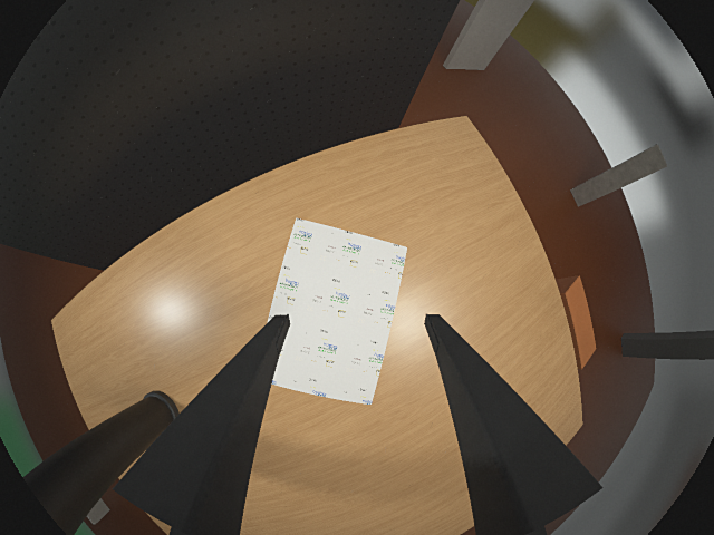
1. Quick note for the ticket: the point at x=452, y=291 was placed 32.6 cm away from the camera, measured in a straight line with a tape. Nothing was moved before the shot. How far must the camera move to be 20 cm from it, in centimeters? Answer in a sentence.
It works out to 12.6 cm.
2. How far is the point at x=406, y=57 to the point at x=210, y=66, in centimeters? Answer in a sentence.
Taking depth into account, the point at x=406, y=57 and the point at x=210, y=66 are 36.1 cm apart.
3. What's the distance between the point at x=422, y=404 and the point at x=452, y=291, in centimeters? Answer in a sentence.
Between the point at x=422, y=404 and the point at x=452, y=291, the distance is 16.4 cm.
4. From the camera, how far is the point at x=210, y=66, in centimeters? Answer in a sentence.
Relative to the camera, the point at x=210, y=66 sits at a depth of 21.5 cm.
